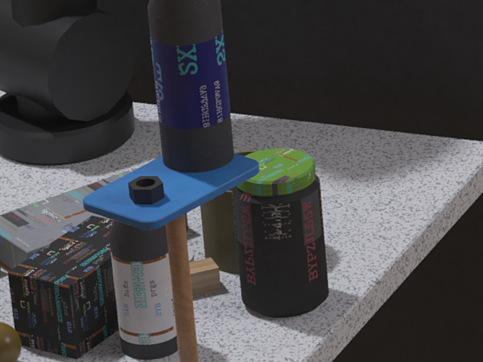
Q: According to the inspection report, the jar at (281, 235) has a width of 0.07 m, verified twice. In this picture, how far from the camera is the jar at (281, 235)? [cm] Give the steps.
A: Real size = 7.0 cm (given)
Edge pixels: (236, 236), (323, 229)
Size in the image = √((323 − 236)² + (236 − 229)²) = 87 px
Focal length ≈ 3810 px
Distance from the camera = focal length × real size ÷ size in the image = 3810 × 7.0 ÷ 87 = 306.6 cm
